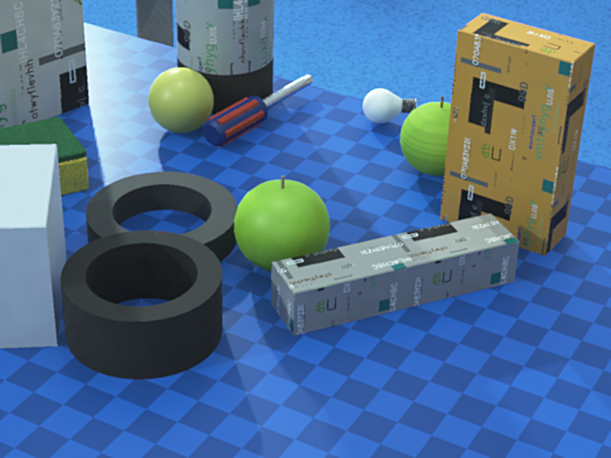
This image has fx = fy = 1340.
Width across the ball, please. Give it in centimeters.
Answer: ~5.5 centimeters
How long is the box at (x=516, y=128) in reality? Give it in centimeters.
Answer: ~15.2 centimeters
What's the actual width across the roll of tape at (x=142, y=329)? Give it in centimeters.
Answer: ~10.6 centimeters
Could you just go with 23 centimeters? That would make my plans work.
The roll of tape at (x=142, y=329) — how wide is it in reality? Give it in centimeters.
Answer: ~10.6 centimeters
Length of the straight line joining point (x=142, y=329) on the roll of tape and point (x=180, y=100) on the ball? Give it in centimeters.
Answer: ~32.3 centimeters
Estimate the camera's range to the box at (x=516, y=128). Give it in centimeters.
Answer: ~99.2 centimeters
